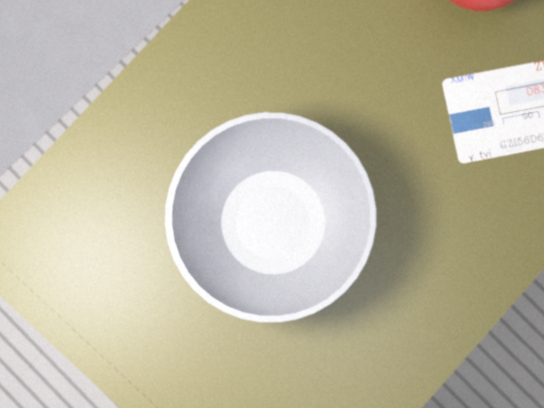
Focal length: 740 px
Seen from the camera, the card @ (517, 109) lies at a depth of 18.3 inches.
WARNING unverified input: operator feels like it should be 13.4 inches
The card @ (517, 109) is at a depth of 18.3 inches.
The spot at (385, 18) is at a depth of 18.7 inches.
